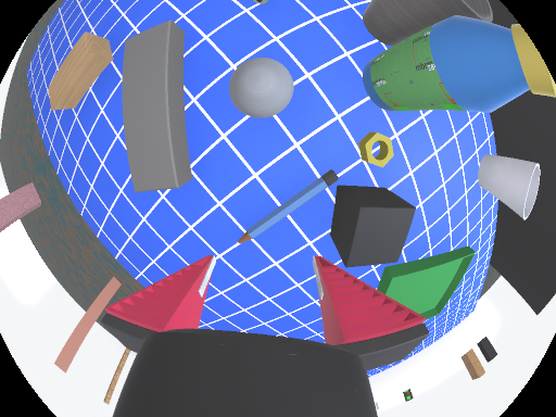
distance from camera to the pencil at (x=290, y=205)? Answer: The camera is 15.4 centimeters from the pencil at (x=290, y=205).
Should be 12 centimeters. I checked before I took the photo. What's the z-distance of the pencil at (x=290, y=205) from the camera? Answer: The depth is 12 centimeters.
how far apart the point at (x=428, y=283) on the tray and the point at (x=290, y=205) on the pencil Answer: I get 21 centimeters.
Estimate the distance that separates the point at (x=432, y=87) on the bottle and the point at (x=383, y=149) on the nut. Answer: 6.3 centimeters
